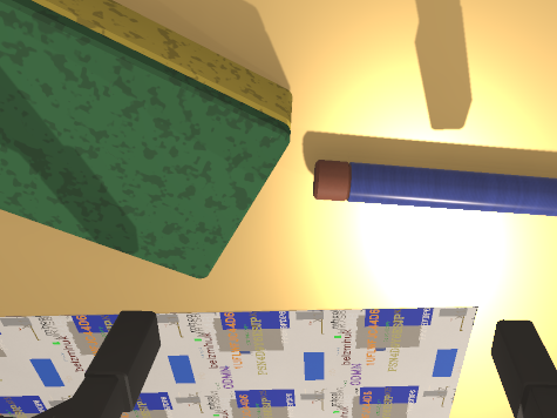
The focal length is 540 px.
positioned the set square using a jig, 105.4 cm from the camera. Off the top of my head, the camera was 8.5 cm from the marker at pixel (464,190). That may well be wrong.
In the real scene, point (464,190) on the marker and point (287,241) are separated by 6.7 cm, point to point.
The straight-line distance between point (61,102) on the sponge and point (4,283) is 11.2 cm.
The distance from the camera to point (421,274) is 20.9 cm.
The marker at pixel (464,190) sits 16.8 cm from the camera.
